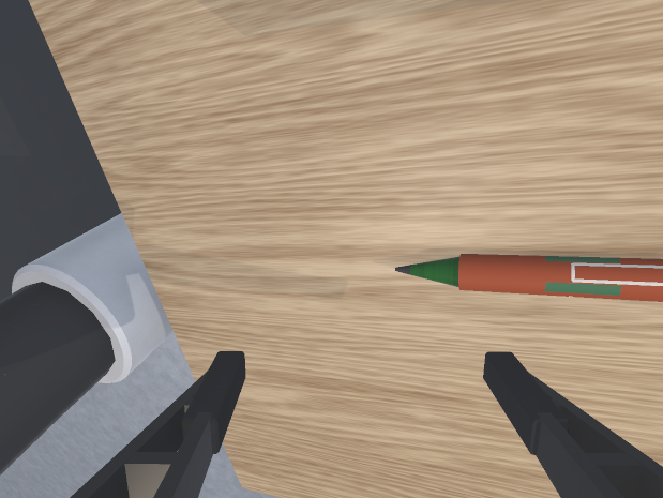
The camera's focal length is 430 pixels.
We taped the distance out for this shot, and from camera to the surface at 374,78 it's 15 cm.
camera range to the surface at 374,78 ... 15 cm
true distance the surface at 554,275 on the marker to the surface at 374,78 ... 9.1 cm
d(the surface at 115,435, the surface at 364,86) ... 278.7 cm
